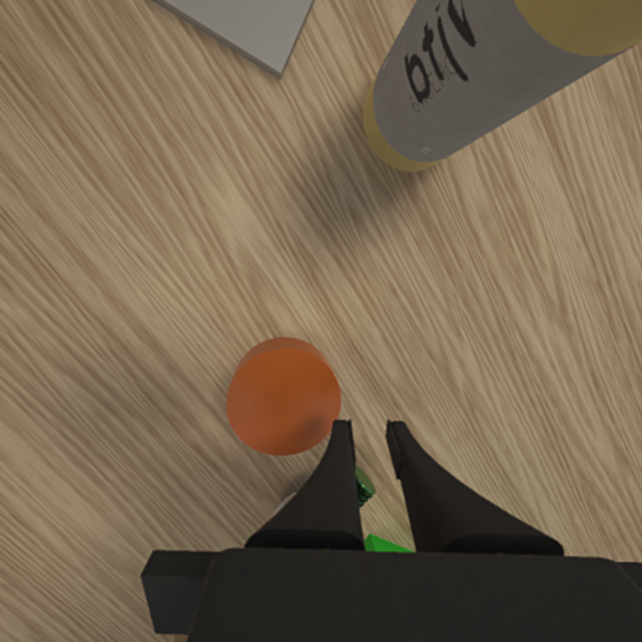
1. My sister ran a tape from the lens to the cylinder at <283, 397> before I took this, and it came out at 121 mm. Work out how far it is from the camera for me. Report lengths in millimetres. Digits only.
121
